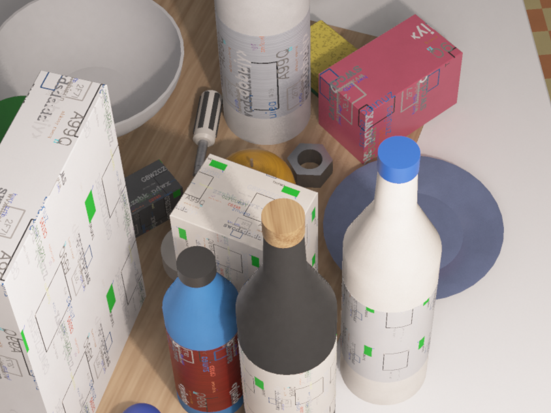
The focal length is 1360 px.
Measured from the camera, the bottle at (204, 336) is 106.1 centimetres away.
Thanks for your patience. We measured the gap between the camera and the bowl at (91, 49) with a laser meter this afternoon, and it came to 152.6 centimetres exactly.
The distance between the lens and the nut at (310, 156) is 142.7 centimetres.
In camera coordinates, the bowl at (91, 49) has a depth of 152.6 centimetres.
